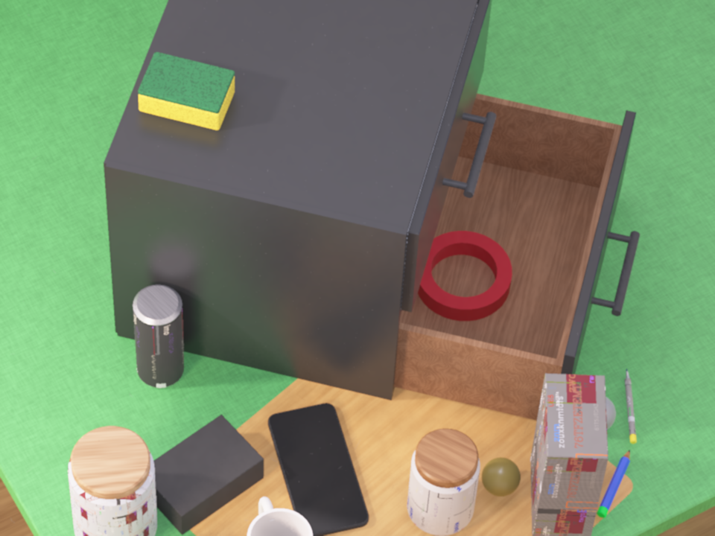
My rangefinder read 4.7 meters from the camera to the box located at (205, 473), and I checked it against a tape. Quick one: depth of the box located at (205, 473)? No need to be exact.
4.7 meters

